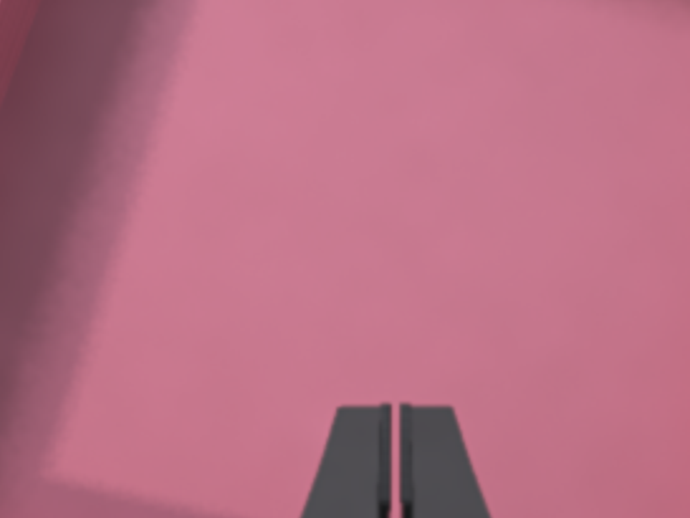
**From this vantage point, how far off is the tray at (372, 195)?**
Approx. 0.228m.

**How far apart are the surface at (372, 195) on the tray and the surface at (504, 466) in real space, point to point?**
Approx. 0.07m.

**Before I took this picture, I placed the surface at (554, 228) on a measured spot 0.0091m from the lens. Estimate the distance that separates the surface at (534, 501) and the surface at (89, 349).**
Approx. 0.104m.

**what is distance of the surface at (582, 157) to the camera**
Approx. 0.236m.

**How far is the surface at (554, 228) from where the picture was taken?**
Roughly 0.229m. The 0.0091m figure must have the wrong number or unit.

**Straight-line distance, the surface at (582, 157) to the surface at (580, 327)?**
Approx. 0.043m.

